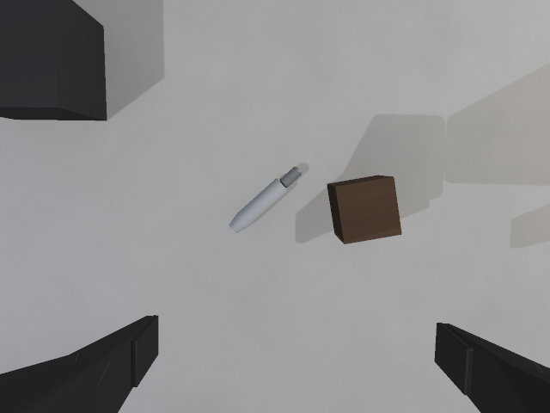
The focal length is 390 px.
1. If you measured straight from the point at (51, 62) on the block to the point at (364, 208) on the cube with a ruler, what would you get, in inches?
5.4 in
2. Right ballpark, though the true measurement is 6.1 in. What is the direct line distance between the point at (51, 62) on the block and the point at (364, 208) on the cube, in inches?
6.1 in
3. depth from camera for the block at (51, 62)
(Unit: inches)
6.5 in
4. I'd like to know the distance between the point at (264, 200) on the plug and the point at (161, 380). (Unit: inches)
4.9 in
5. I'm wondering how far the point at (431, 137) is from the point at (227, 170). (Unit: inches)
4.6 in
